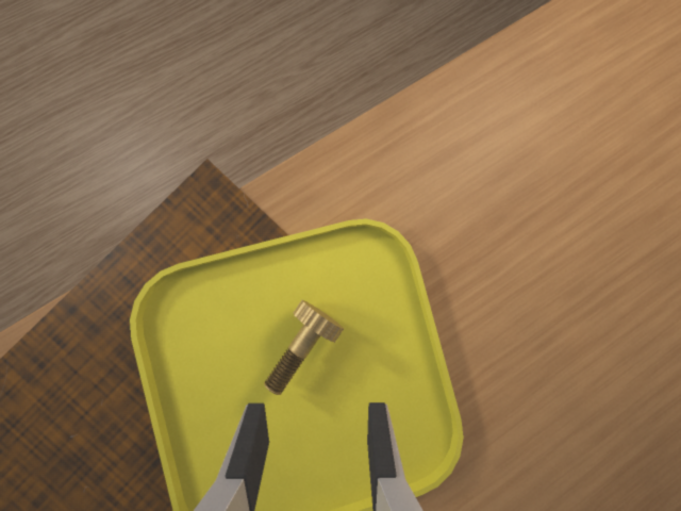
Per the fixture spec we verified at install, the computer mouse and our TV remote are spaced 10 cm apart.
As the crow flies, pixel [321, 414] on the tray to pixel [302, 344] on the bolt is 6.8 cm.
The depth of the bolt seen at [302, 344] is 23.6 cm.
